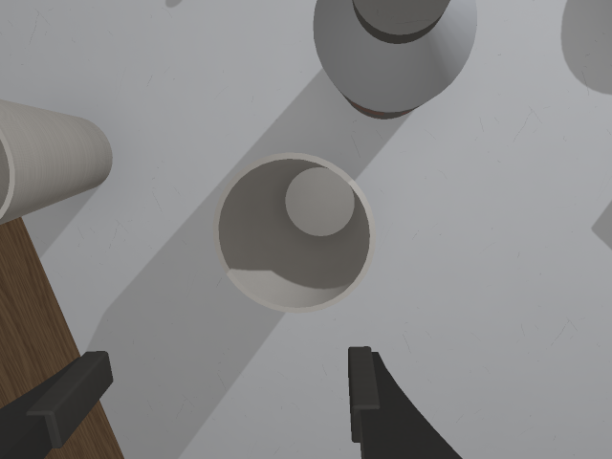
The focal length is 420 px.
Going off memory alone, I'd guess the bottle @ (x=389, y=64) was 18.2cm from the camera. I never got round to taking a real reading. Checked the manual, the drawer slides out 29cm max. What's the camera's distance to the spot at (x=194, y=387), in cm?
37.5cm
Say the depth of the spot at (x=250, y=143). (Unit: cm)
32cm
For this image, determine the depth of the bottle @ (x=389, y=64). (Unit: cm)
15.1cm
